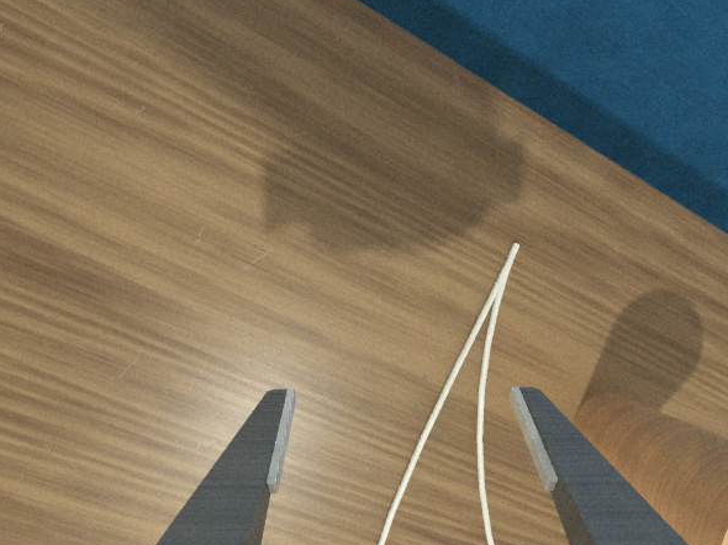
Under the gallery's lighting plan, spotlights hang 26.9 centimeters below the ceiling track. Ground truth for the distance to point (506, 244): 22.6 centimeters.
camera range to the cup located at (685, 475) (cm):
17.2
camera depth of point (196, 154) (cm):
19.5
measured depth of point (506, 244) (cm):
22.6
